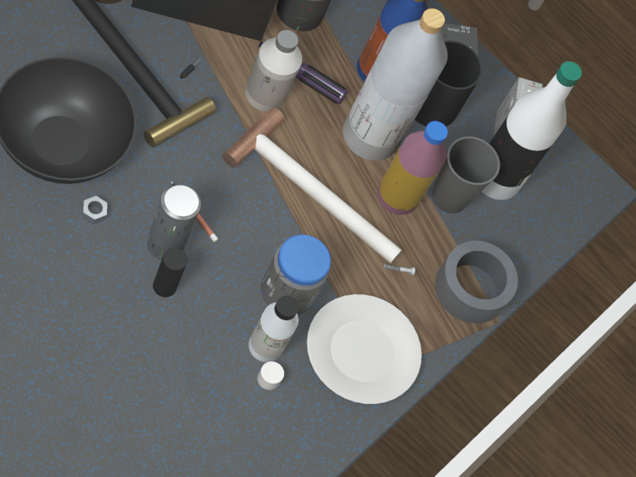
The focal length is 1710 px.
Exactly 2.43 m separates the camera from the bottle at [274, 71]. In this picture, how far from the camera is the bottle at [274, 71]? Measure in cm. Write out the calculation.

Distance ≈ 243.0 cm (from the question)
So the depth is 243.0 cm.
